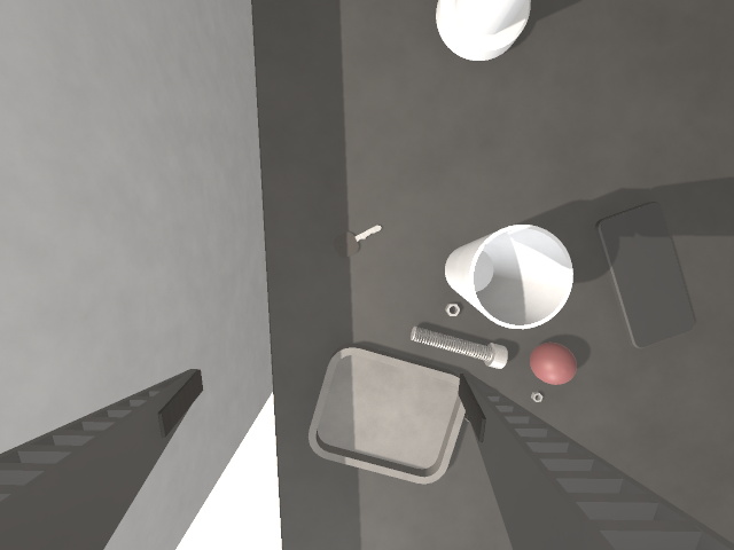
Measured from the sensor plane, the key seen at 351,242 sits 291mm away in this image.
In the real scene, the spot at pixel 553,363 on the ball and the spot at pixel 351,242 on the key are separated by 198mm, point to point.
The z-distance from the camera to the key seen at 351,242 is 291mm.
